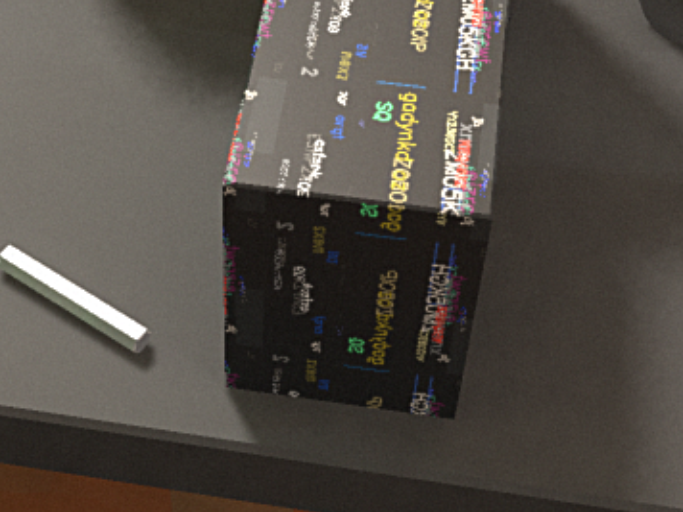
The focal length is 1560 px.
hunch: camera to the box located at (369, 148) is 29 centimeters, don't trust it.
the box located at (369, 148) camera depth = 37.1 centimeters
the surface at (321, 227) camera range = 37 centimeters
